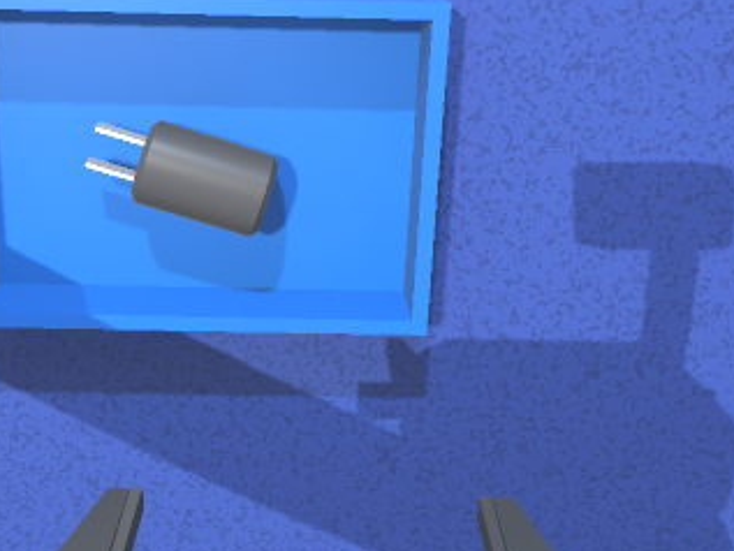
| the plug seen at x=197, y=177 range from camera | 26.6cm. |
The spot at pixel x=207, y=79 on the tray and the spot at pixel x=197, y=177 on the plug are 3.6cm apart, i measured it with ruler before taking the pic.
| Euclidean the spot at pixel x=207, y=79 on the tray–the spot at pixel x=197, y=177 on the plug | 3.6cm. |
